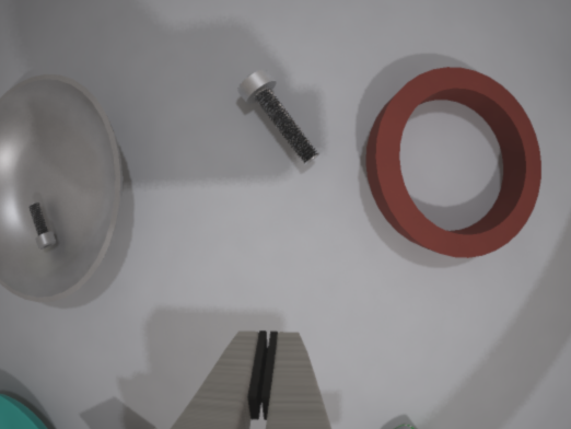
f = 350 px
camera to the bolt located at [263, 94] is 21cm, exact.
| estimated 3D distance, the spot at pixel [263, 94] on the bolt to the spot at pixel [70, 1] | 20.9cm |
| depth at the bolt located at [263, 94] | 21cm |
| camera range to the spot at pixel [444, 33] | 22cm |
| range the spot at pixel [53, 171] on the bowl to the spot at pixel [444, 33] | 31.6cm |
